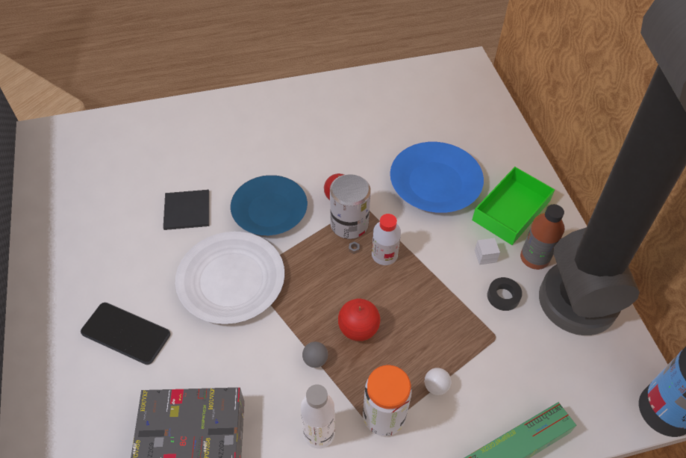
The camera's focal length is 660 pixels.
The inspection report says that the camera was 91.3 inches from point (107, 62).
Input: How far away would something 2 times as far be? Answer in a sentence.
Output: That comes to 182.6 inches.
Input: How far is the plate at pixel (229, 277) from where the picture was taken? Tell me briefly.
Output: 43.1 inches from the camera.
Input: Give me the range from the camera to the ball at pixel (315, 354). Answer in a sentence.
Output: That's 38.4 inches.
